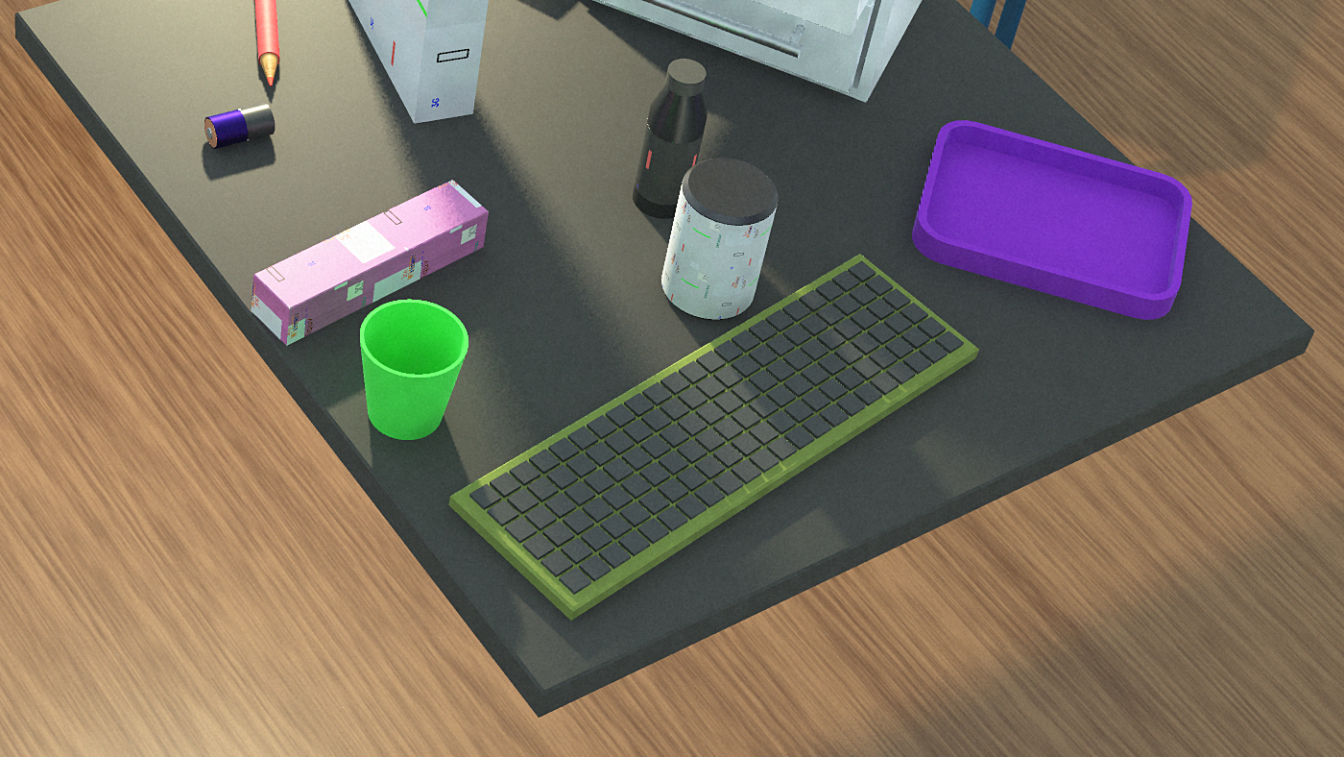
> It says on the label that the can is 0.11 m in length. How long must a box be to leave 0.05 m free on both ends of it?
0.21 m
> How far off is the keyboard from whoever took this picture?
approx. 1.7 m
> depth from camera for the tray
approx. 1.92 m
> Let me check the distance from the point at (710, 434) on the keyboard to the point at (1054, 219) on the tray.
approx. 0.37 m
